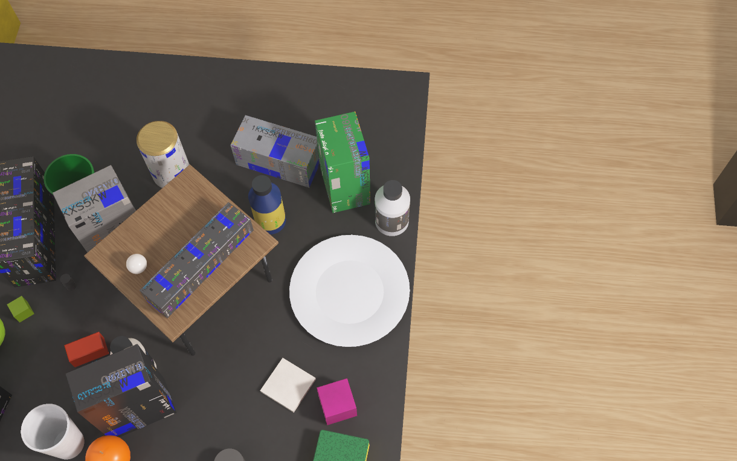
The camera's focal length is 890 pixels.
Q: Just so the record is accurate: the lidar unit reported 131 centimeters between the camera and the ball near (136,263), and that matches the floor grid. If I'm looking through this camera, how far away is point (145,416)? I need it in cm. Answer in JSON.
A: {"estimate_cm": 135}
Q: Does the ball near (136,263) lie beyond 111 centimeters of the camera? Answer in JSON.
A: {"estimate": true}
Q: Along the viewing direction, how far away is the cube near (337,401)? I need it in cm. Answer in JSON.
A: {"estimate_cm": 135}
